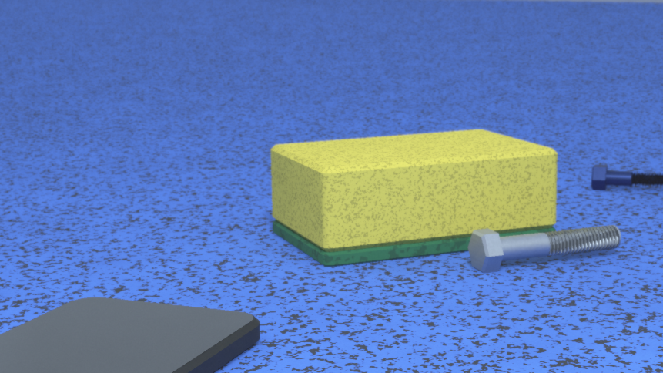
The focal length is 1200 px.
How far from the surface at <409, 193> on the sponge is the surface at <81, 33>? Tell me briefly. 1641 mm or so.
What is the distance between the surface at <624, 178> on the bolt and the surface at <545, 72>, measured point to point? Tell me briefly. Looks like 635 mm.
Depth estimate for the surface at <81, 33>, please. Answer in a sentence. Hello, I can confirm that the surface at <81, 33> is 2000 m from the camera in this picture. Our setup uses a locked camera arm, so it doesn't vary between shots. I think there's been a mix-up: it looks like 2044 mm, not 2000 m.
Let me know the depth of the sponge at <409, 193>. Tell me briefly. About 490 mm.
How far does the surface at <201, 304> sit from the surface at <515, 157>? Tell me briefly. Straight line: 153 mm.
